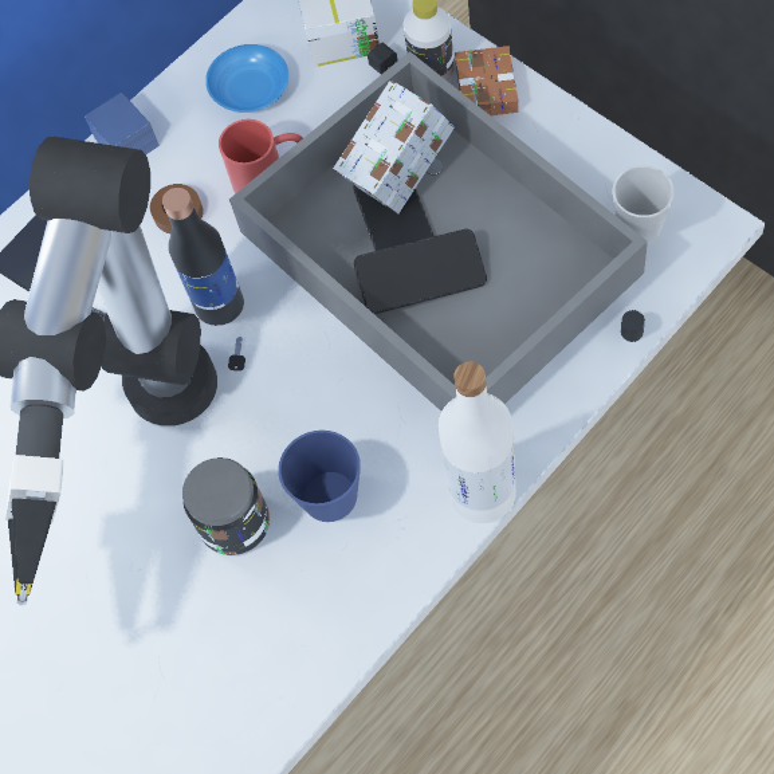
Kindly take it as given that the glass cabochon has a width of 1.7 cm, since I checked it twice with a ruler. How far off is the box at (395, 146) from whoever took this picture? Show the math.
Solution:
Physical size ~ 9.6 cm
Edge pixels: (362, 125), (427, 167)
Size in the image = sqrt((427 - 362)**2 + (167 - 125)**2) = 77 px
Focal length ~ 1510 px
Distance from the camera = focal length * physical size / size in the image = 1510 * 9.6 / 77 = 188.3 cm
